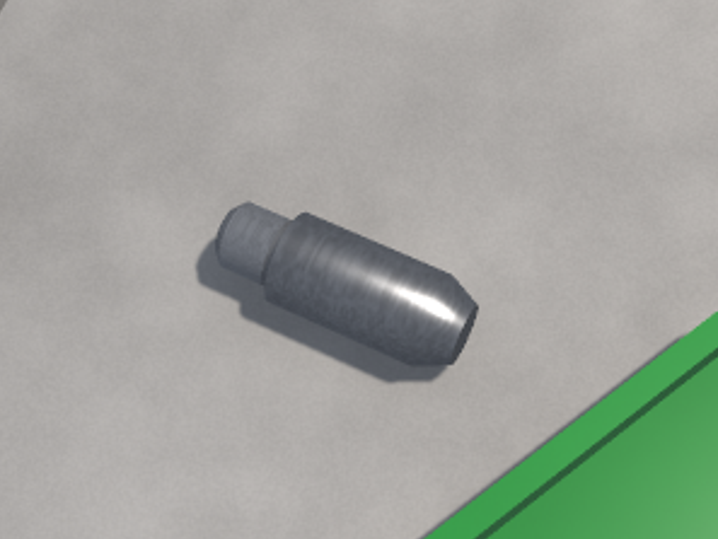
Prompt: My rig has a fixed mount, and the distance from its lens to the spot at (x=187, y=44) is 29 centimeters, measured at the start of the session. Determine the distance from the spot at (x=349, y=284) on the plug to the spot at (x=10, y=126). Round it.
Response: 9 centimeters

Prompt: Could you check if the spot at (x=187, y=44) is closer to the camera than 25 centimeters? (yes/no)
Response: no

